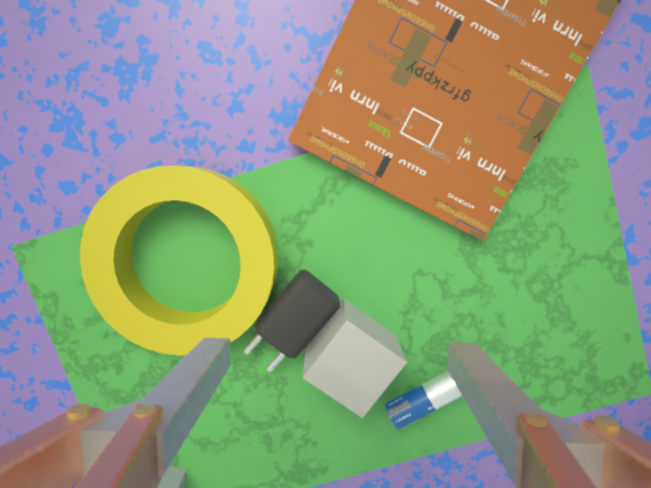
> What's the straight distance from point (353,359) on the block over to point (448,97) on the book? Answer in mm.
164 millimetres
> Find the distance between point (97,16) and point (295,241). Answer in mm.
180 millimetres
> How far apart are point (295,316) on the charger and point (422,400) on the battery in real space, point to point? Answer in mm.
101 millimetres
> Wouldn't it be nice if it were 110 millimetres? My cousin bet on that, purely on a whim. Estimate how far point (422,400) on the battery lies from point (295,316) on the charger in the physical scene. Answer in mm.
101 millimetres
